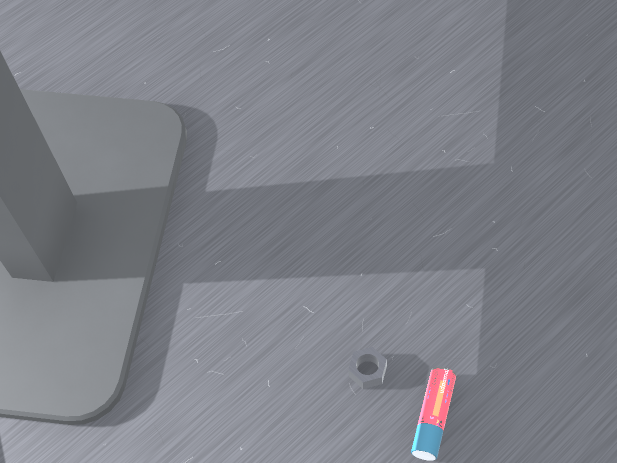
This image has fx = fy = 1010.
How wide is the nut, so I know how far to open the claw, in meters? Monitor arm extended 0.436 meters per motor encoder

0.02

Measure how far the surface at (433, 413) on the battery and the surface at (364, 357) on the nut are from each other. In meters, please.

0.053

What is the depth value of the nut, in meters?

0.566

